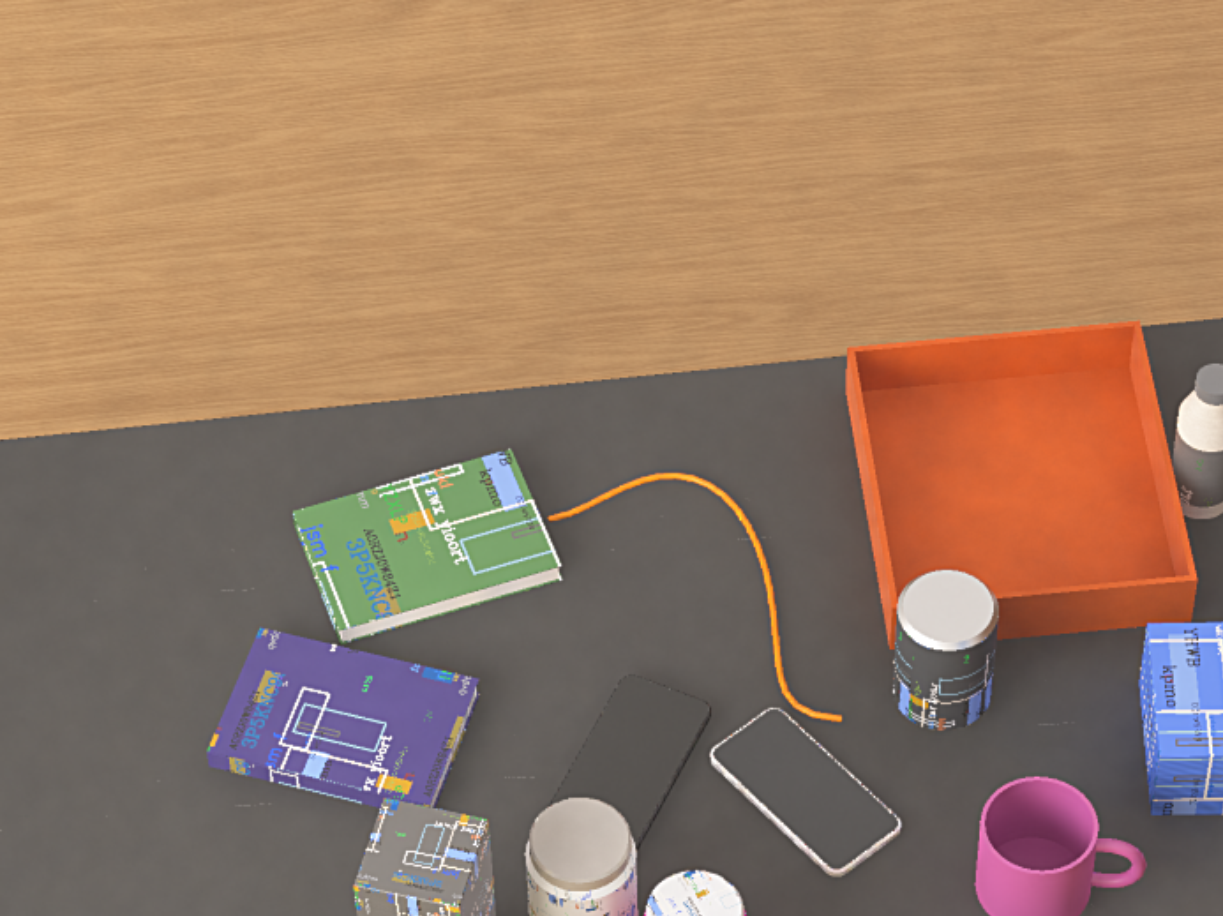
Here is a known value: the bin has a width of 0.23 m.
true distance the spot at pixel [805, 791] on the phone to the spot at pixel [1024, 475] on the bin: 0.33 m
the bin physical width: 0.23 m
